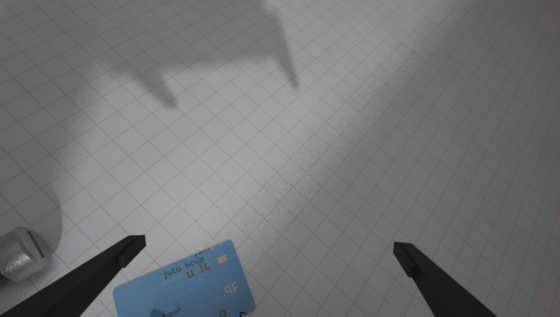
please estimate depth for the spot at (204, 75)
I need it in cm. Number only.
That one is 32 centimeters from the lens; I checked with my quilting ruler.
32

